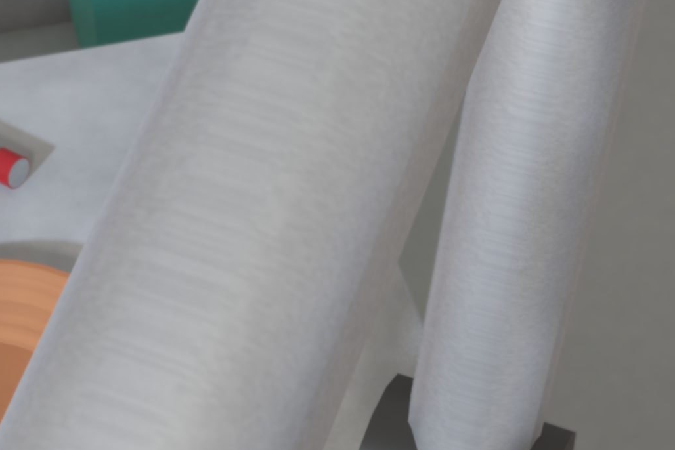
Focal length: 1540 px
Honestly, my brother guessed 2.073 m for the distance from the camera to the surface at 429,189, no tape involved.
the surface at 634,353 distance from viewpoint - 1.885 m
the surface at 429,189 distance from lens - 2.079 m
